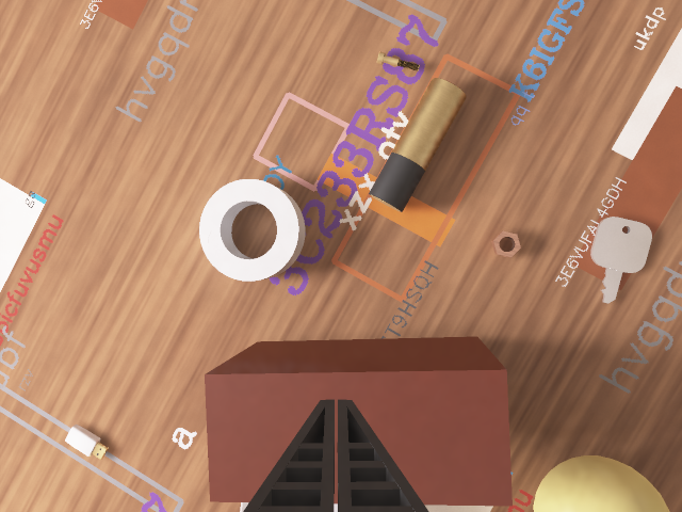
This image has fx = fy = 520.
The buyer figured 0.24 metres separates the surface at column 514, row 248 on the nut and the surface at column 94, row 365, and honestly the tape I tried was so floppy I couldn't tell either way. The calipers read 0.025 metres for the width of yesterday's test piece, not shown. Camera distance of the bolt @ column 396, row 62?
0.288 metres.
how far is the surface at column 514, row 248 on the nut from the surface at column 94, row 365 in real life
0.255 metres.
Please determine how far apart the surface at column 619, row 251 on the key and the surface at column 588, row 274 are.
0.02 metres.
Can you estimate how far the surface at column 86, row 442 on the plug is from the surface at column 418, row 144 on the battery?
0.258 metres.
